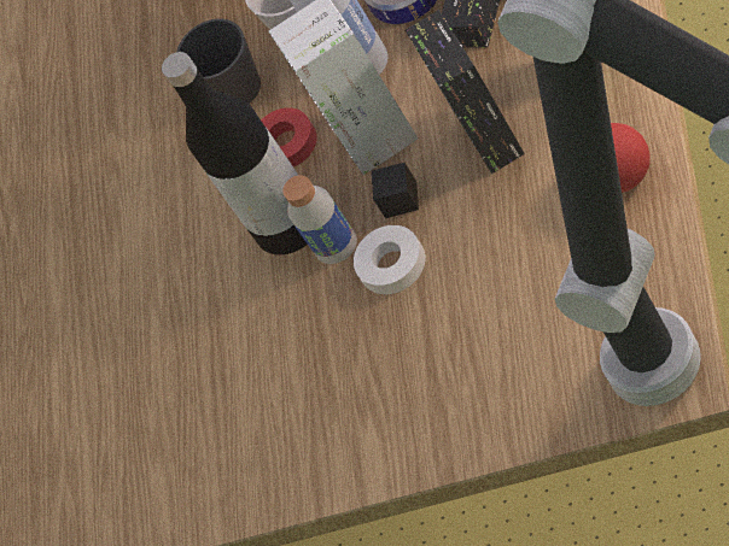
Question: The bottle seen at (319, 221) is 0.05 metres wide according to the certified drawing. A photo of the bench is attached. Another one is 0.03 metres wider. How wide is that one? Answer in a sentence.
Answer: Going by the figure you gave, it's 0.08 metres.

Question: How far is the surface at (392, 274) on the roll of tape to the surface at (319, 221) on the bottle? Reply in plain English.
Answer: Straight-line distance, the surface at (392, 274) on the roll of tape to the surface at (319, 221) on the bottle: 0.1 metres.

